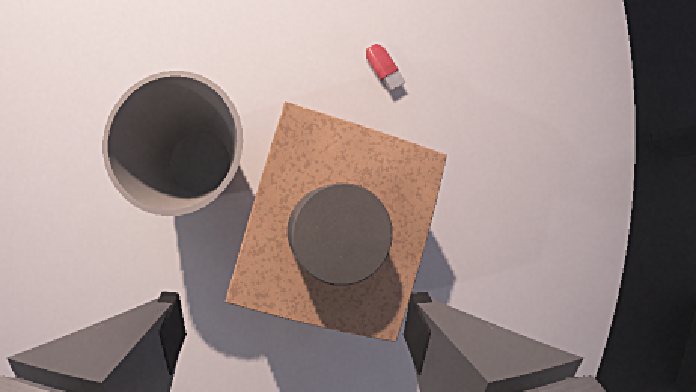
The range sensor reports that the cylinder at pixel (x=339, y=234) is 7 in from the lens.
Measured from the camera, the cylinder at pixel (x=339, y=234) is 7 in away.
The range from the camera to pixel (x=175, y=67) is 11 in.
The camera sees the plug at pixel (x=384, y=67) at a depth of 12 in.
